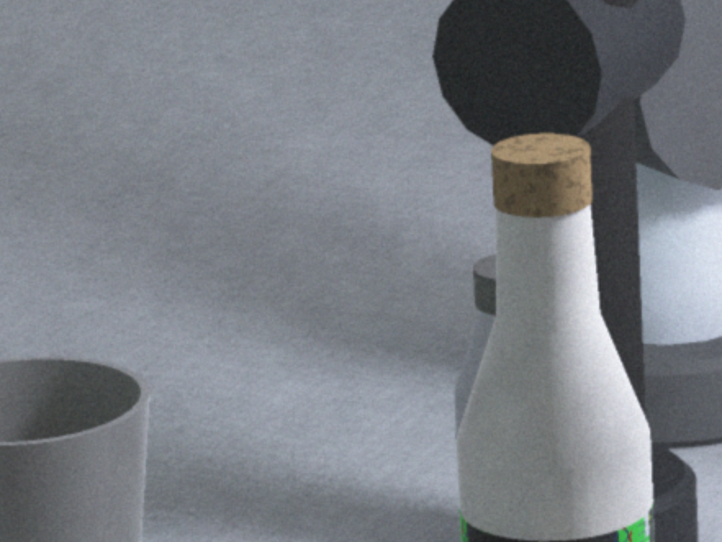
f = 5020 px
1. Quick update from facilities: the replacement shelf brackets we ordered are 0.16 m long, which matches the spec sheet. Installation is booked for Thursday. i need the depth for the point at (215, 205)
2.23 m.
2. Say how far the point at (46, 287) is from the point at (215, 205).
0.12 m.
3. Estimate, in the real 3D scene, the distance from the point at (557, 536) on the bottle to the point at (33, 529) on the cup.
0.22 m.
